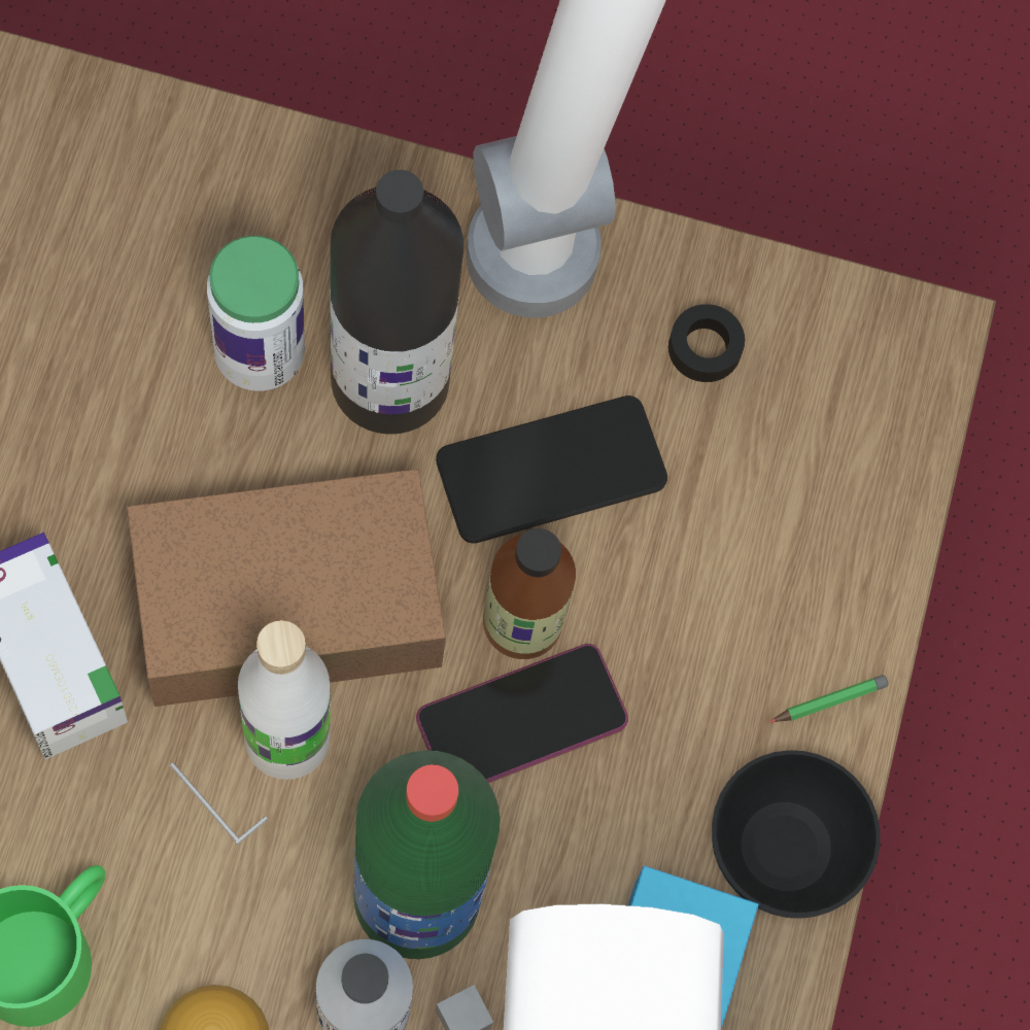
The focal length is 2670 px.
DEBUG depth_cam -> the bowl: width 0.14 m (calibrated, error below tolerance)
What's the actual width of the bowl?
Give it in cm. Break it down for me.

Real size = 14.0 cm (as stated)
No estimate is needed, so the answer is 14.0 cm.
